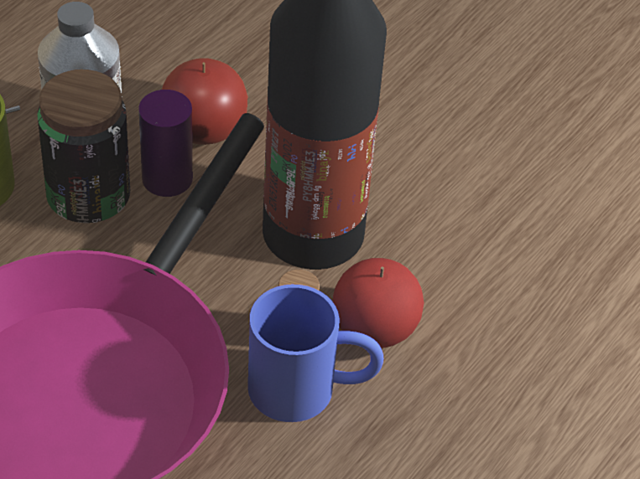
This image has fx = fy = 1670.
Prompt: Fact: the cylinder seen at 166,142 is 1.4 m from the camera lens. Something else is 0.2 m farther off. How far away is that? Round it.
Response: 1.6 m

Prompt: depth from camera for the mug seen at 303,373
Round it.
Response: 1.3 m

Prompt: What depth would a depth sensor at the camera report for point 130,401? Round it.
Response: 1.3 m

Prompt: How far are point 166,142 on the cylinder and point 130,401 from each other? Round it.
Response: 0.2 m

